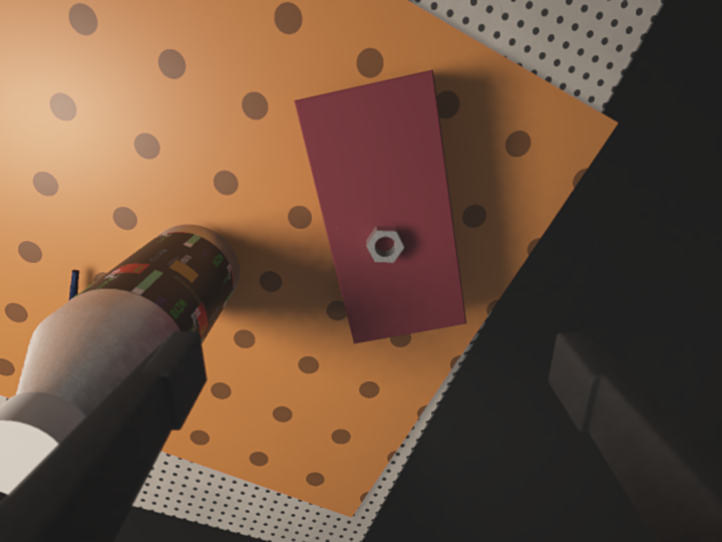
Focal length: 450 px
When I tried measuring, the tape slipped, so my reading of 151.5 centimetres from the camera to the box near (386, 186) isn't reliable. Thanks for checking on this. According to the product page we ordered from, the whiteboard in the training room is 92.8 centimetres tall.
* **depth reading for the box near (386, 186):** 21.7 centimetres
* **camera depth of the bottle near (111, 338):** 16 centimetres
